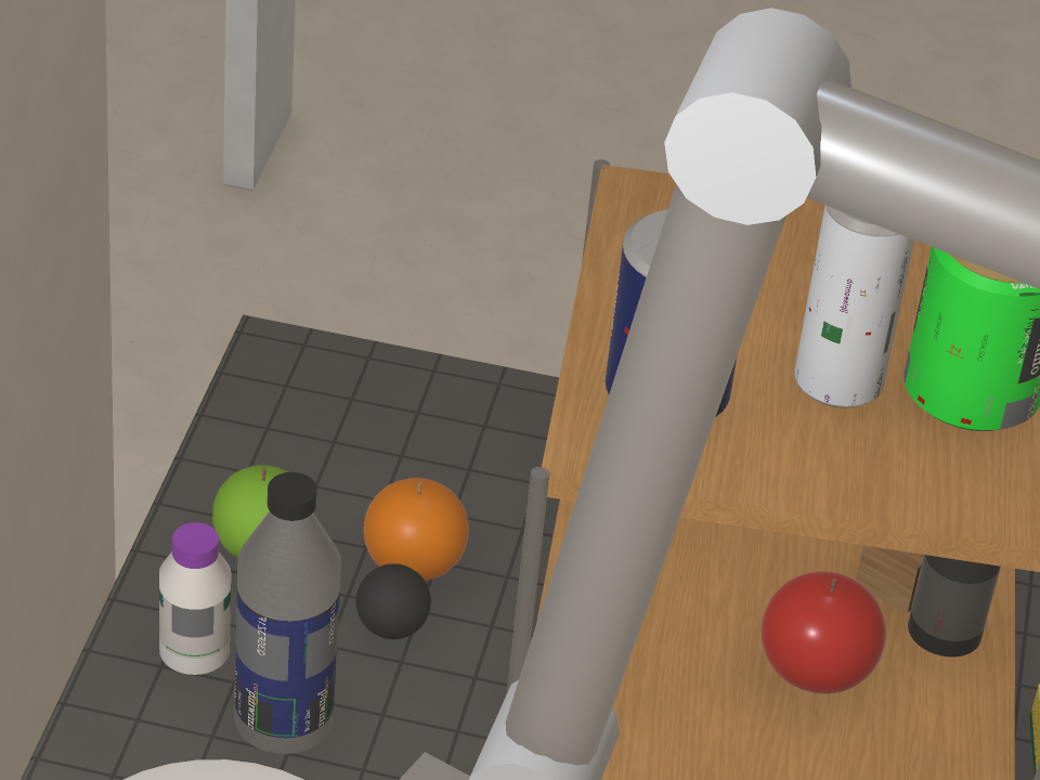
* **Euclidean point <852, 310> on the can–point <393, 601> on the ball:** 0.41 m
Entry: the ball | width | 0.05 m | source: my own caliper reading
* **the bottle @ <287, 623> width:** 0.06 m
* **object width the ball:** 0.05 m
